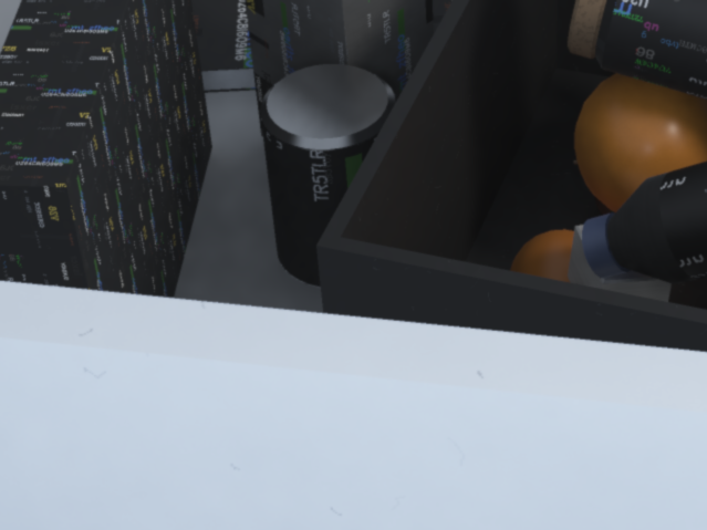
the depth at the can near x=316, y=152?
1035 mm

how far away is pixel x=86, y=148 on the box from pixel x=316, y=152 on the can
161 mm

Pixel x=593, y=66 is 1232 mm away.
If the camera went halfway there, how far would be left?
616 mm

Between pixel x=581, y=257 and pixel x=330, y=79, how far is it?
180 mm

